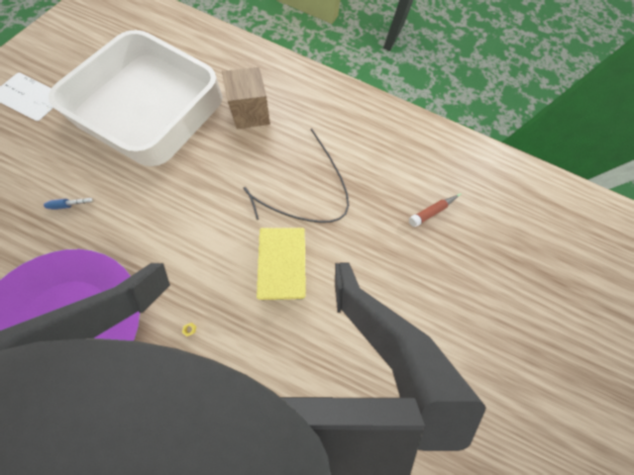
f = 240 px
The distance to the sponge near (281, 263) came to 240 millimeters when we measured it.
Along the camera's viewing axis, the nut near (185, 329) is 233 millimeters out.
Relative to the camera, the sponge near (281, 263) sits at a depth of 240 millimeters.
